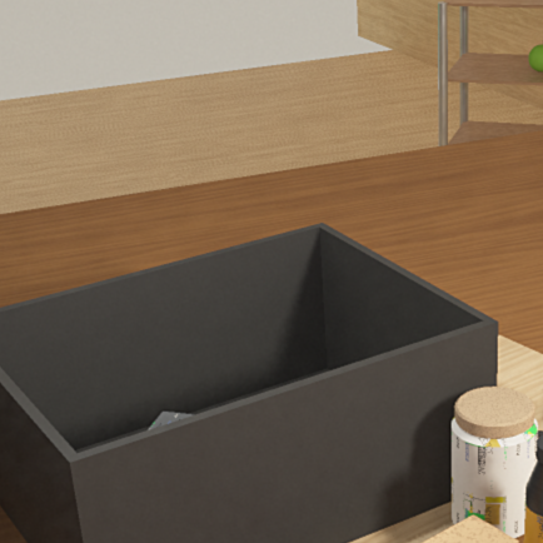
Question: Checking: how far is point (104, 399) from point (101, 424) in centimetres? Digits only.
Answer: 2.7

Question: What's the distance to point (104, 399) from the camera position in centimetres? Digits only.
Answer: 131

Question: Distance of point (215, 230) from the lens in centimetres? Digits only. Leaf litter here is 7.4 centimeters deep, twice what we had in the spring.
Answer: 184.7

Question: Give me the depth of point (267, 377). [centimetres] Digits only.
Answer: 140

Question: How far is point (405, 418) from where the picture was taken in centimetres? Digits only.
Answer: 112.1

